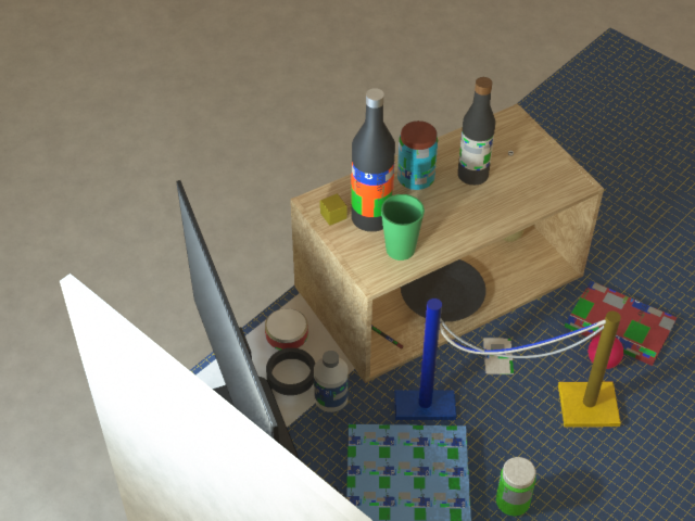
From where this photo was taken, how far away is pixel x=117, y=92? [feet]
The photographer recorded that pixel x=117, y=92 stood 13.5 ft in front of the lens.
13.5
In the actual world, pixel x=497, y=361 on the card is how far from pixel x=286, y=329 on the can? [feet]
1.4
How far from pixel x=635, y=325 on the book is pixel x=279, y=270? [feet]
4.8
